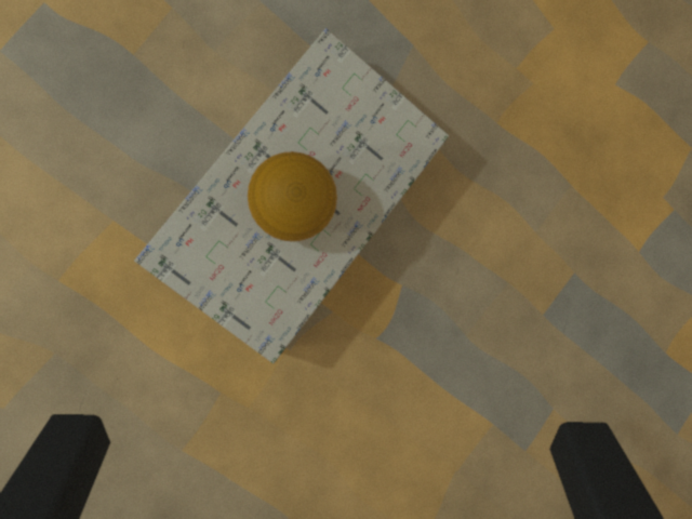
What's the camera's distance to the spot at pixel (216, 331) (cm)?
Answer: 40.7cm
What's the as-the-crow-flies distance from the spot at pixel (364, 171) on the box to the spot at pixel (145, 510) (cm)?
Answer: 30.5cm
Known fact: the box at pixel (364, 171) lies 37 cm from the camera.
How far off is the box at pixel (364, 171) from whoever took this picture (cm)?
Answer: 37cm
